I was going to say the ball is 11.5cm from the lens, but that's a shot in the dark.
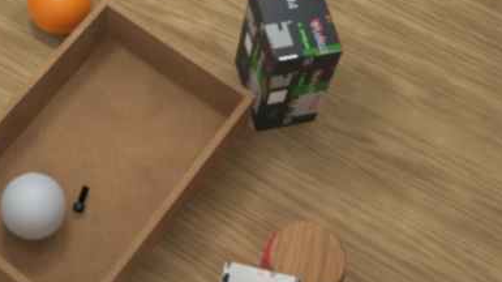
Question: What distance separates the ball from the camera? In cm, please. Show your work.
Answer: True size ≈ 6.4 cm
Opposite edges: (0, 206), (64, 206)
Size in pixels = 64 − 0 = 64 px
Focal length ≈ 960 px
Distance from the camera = focal length × true size ÷ size in pixels = 960 × 6.4 ÷ 64 = 96.0 cm
